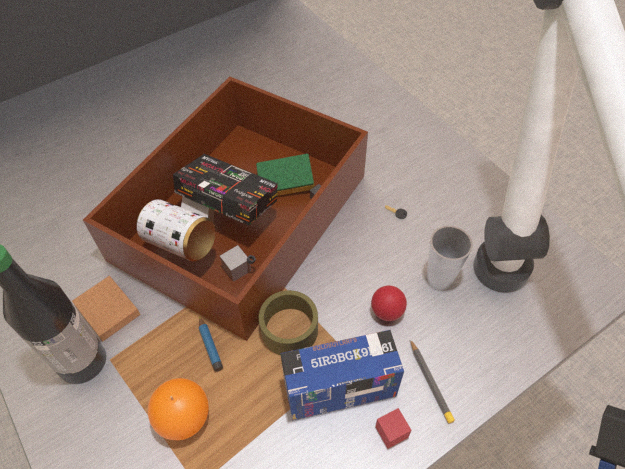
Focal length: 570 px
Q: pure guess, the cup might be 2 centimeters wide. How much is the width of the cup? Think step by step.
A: Distance from the camera ~ 88.7 cm
Edges: (429, 248), (462, 266)
Apparent size = sqrt((462 - 429)**2 + (266 - 248)**2) = 38 px
Physical size = distance from the camera * apparent size / focal length = 88.7 * 38 / 570 = 5.9 cm
